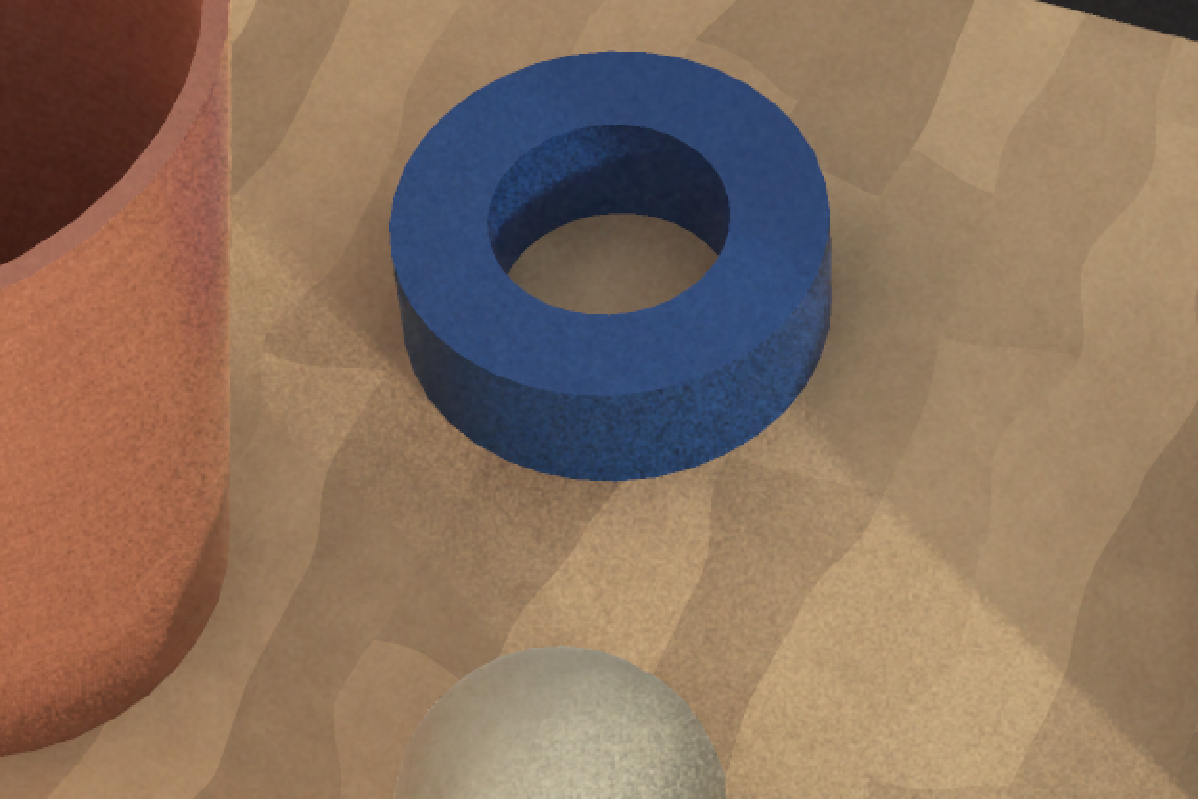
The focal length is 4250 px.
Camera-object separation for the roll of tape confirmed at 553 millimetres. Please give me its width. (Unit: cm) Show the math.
Distance = 55.3 cm (as stated)
Endpoints: (395, 273), (828, 259)
Apparent span = √((828 − 395)² + (273 − 259)²) = 433 px
True span = distance × apparent span ÷ focal length = 55.3 × 433 ÷ 4250 = 5.6 cm
